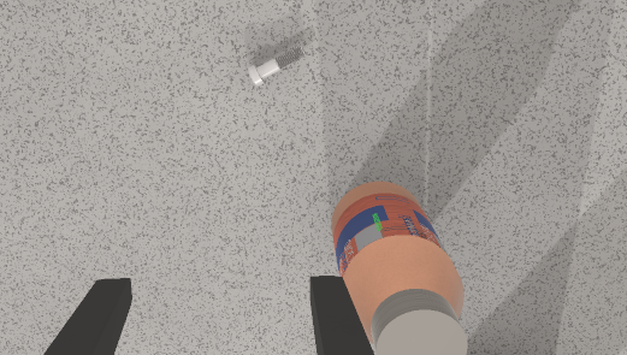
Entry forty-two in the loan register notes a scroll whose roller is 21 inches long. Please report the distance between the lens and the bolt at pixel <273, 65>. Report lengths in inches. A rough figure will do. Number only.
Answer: 10
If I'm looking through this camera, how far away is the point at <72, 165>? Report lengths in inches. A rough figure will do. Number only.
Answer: 11
